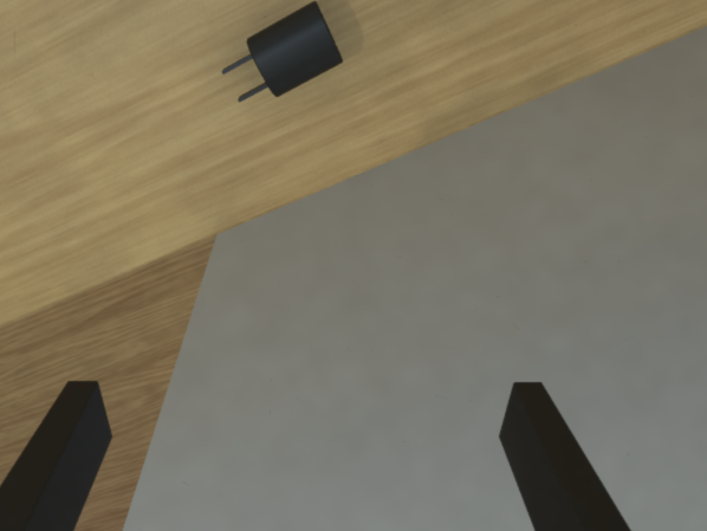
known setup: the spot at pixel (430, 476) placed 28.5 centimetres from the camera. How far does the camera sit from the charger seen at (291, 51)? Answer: It's 16 centimetres away.
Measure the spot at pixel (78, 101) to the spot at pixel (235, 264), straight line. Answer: I get 43.6 centimetres.
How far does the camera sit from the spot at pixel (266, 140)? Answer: 18.8 centimetres from the camera.
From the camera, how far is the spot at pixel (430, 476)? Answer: That's 28.5 centimetres.
